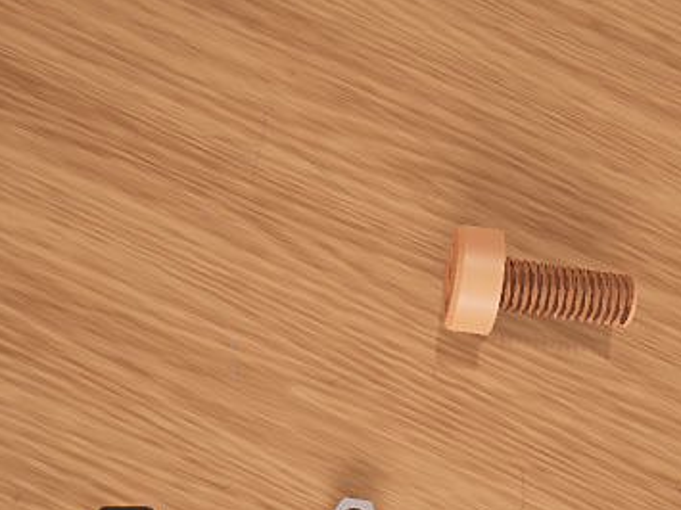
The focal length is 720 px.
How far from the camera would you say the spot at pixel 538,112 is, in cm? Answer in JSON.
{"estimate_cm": 23.4}

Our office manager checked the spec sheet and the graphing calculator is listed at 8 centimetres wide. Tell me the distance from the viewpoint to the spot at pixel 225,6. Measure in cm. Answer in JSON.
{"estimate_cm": 24.3}

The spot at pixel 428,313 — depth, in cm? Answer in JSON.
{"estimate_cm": 21.6}

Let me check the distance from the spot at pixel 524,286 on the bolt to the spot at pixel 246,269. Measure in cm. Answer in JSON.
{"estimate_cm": 8.2}

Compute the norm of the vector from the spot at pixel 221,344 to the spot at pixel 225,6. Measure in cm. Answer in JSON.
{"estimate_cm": 11.1}

